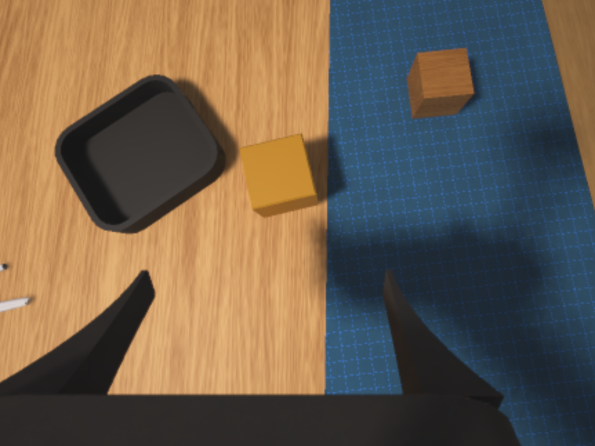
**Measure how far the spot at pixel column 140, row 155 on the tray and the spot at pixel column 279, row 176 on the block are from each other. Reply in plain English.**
They're about 5.4 inches apart.

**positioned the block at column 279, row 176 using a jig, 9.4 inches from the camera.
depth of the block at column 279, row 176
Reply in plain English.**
9.4 inches from the camera.

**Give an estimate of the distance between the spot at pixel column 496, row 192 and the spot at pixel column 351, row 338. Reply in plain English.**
Straight line: 6.3 inches.

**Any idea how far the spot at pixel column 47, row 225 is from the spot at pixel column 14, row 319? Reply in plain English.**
Straight line: 3 inches.

